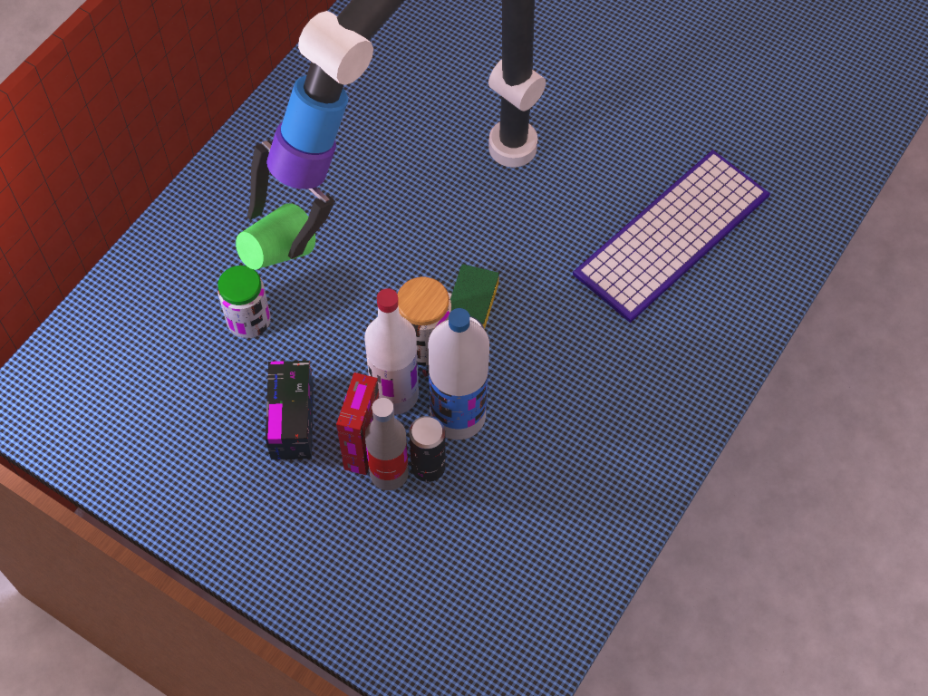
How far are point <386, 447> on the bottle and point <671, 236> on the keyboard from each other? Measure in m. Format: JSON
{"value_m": 0.66}

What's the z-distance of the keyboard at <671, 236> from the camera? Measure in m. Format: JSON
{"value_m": 2.33}

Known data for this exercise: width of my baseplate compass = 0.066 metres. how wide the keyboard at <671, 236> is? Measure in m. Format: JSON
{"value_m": 0.13}

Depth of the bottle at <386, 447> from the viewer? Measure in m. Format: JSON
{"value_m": 1.99}

